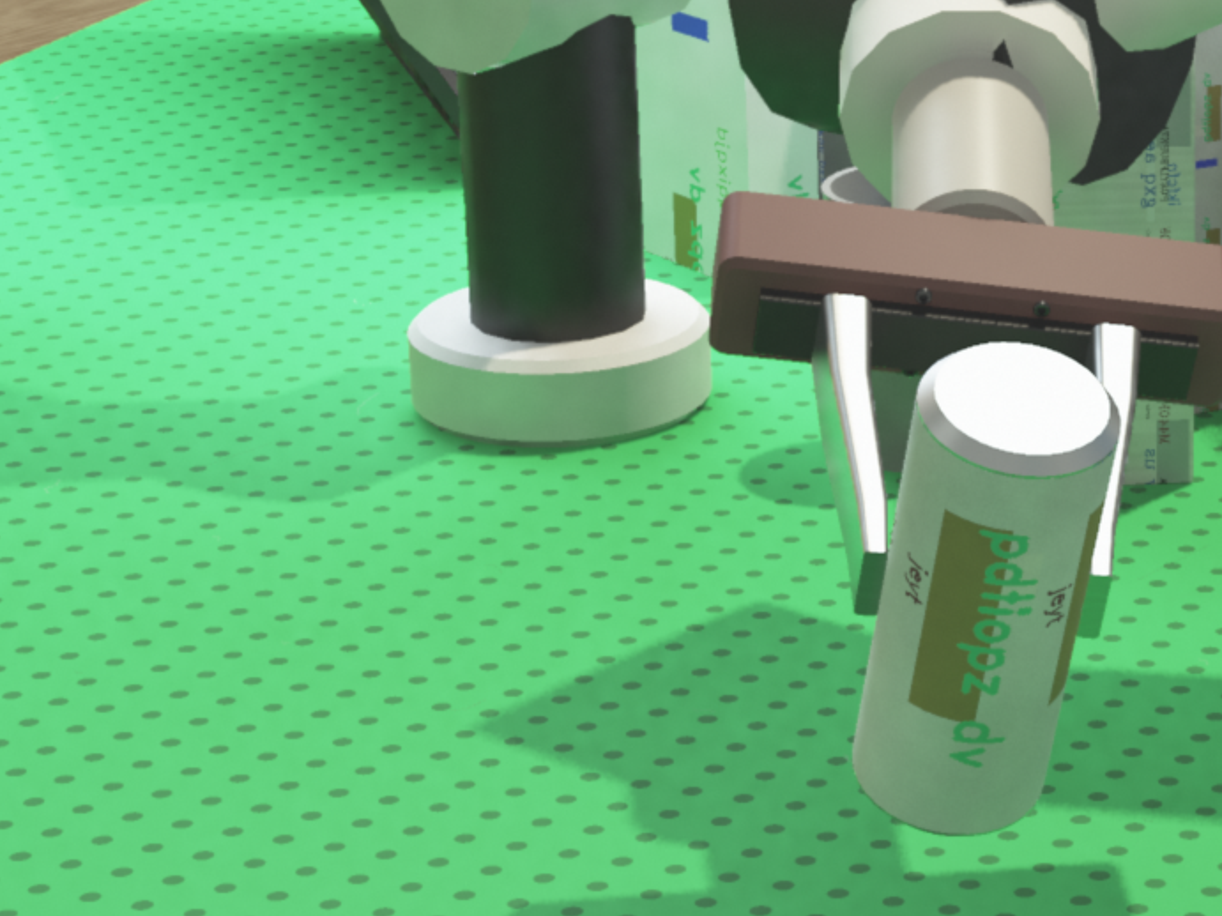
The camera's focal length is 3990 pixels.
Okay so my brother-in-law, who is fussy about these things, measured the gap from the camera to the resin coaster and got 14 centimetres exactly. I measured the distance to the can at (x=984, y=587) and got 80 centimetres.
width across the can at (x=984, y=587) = 4 centimetres
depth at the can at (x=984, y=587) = 80 centimetres
